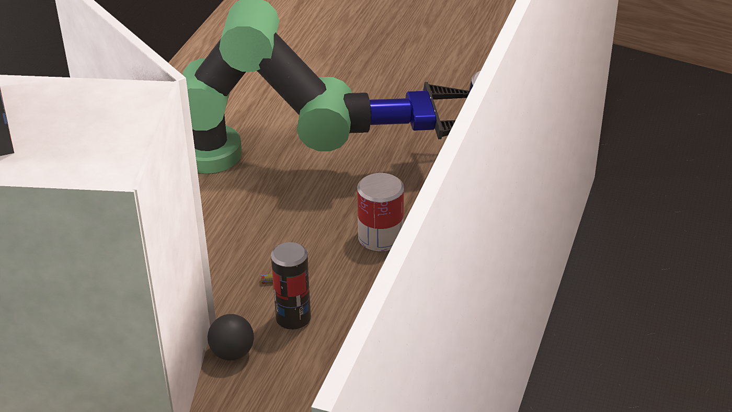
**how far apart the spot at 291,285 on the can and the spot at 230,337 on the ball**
11 cm

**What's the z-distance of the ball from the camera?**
171 cm

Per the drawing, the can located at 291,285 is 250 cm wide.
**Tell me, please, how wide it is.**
That 250 cm doesn't fit this picture. I'd estimate 5 cm.

